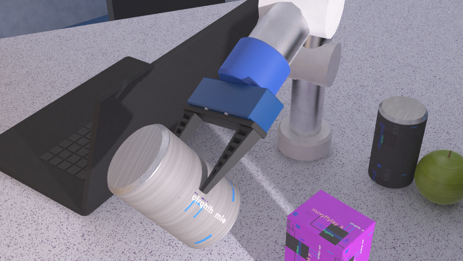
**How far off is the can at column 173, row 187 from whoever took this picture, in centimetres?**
51.3 cm

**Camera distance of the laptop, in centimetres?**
72 cm

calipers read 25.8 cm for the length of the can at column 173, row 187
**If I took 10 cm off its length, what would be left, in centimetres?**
15.8 cm

